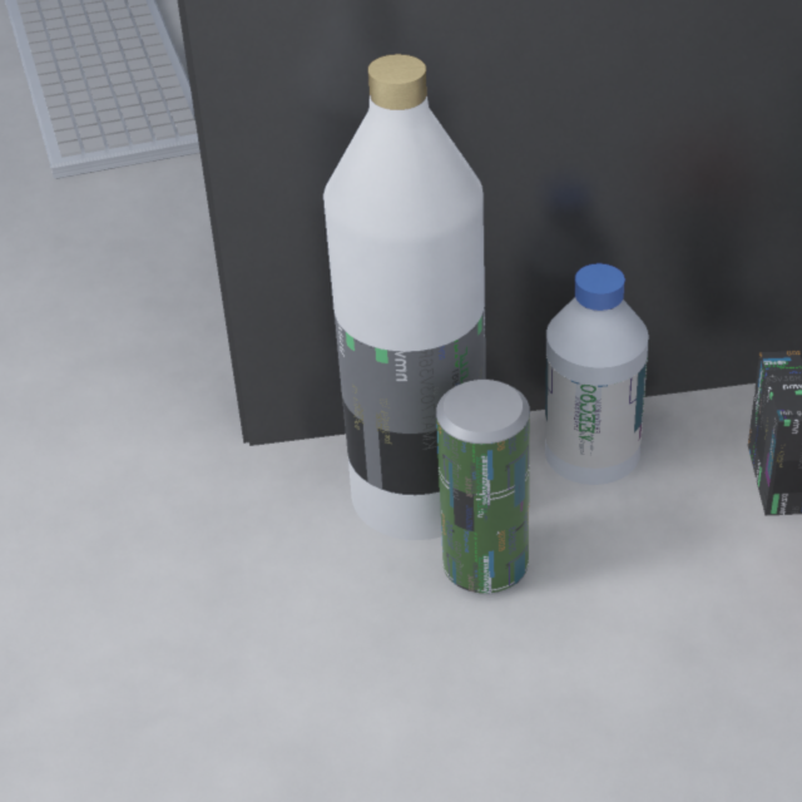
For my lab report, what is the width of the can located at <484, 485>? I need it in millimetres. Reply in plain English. Width-wise, the can located at <484, 485> comes in at 51 millimeters.
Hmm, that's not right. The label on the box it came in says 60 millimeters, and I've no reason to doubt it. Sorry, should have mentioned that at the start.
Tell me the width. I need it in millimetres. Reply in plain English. In reality, the can located at <484, 485> is 60 millimeters wide.
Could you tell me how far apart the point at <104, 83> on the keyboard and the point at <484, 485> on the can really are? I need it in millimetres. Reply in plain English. The 3D distance between the point at <104, 83> on the keyboard and the point at <484, 485> on the can comes to 788 millimeters.
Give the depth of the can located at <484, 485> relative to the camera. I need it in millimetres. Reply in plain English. Measured from the camera, the can located at <484, 485> is 1105 millimeters away.
